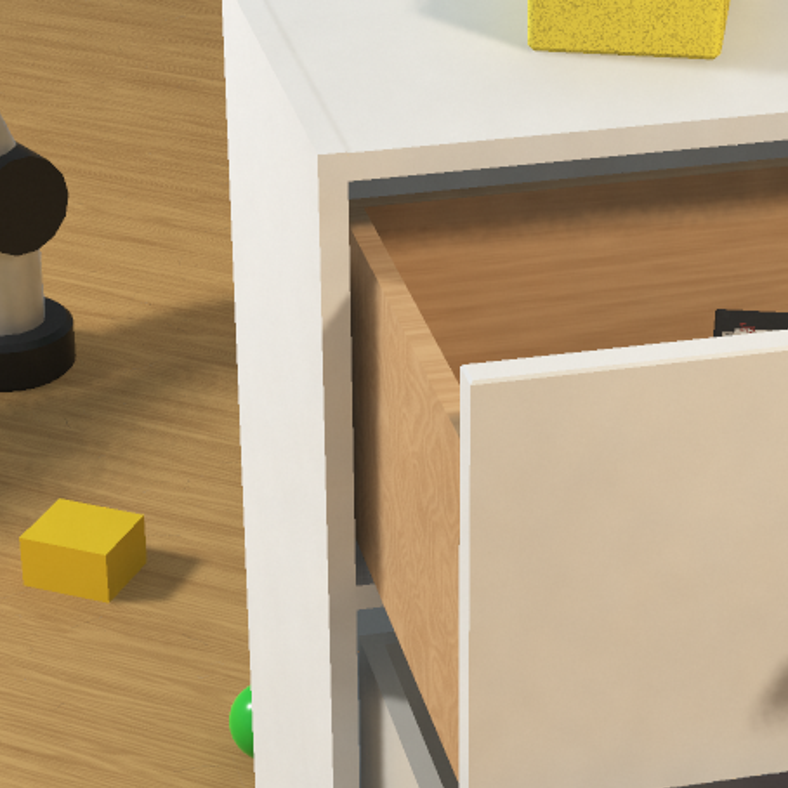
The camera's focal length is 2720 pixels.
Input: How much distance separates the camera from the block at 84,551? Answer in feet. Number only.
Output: 5.1
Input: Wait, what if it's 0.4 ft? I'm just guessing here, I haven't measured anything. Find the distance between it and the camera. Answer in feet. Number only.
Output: 5.1
